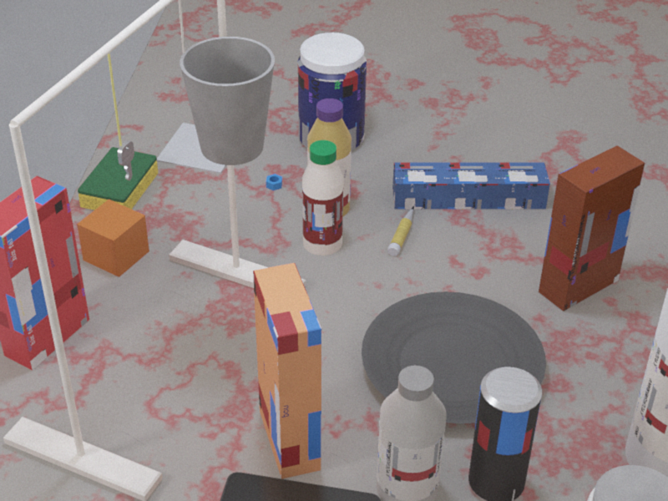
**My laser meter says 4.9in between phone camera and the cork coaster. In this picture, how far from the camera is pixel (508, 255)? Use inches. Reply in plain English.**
Depth: 52.6in.

